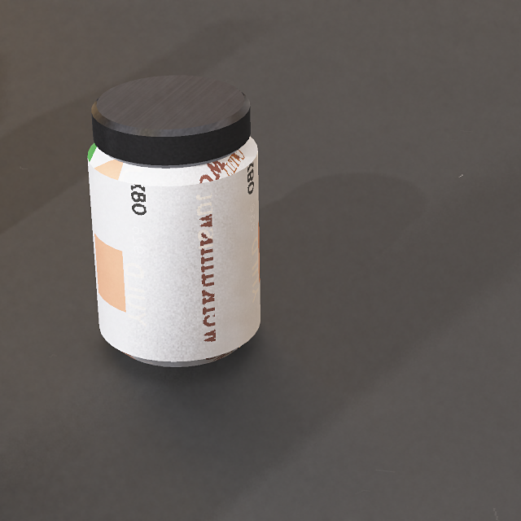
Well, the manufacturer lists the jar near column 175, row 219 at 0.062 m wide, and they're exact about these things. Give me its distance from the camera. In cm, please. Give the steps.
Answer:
True span: about 6.2 cm (given)
Edges: (92, 222), (258, 219)
Span in the image = sqrt((258 - 92)^2 + (222 - 219)^2) = 166 px
Focal length: about 1560 px
Depth = focal length * true span / span in the image = 1560 * 6.2 / 166 = 58.3 cm
